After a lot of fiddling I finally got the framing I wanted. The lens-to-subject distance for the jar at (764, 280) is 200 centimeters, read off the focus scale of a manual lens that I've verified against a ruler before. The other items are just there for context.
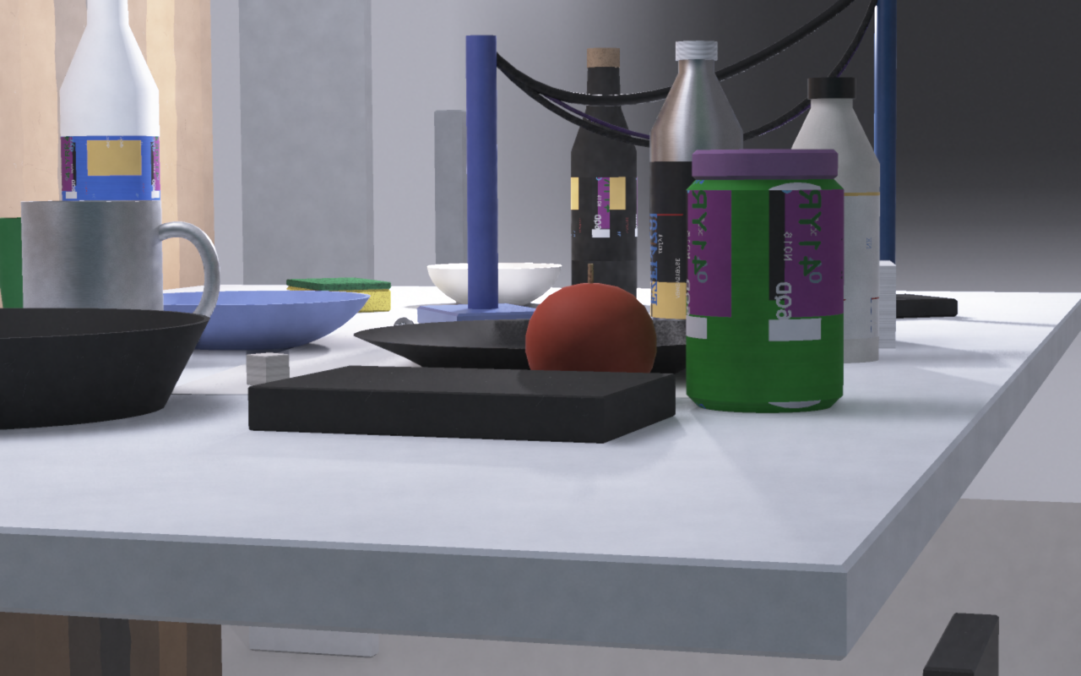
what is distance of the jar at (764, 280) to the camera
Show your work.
Distance ≈ 200.0 cm, as given
No estimate is needed, so the answer is 200.0 cm.
